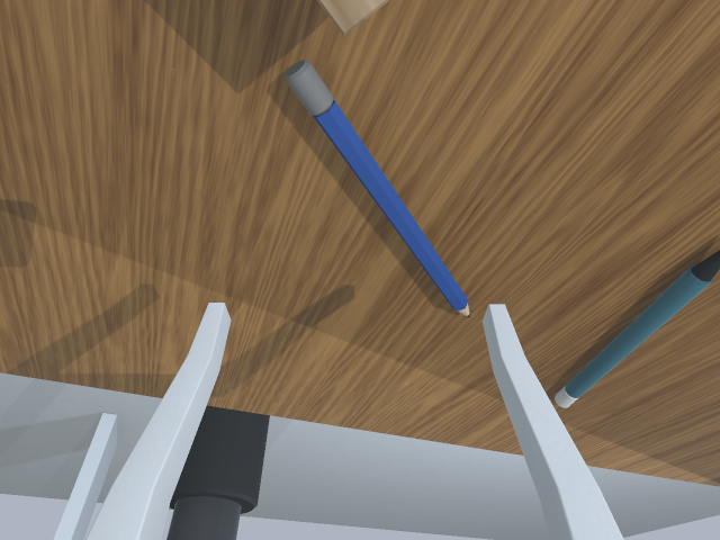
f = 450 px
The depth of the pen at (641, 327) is 21.6 cm.
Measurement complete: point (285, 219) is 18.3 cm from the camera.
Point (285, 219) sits 18.3 cm from the camera.
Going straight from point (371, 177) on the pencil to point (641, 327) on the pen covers 16.6 cm.
